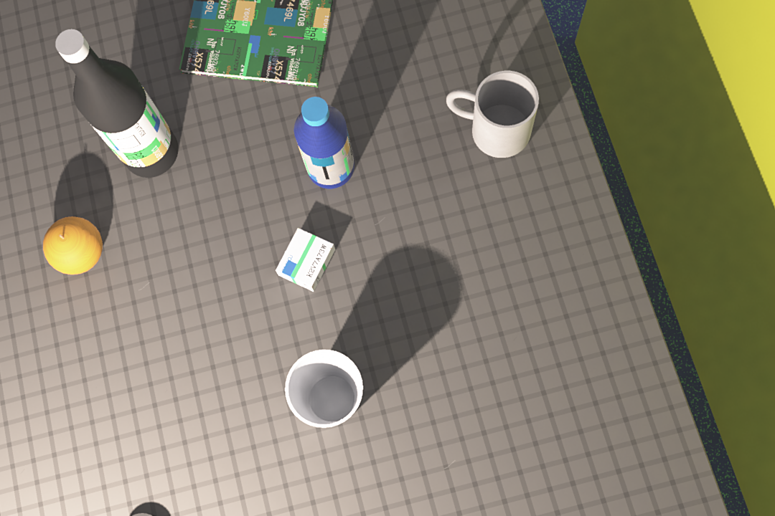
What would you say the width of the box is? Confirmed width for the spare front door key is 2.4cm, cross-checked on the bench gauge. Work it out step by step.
Distance from the camera: about 120.1 cm
Endpoints: (286, 249), (324, 268)
Size in the image = sqrt((324 - 286)^2 + (268 - 249)^2) = 42 px
Focal length: about 980 px
Real size = distance from the camera * size in the image / focal length = 120.1 * 42 / 980 = 5.1 cm
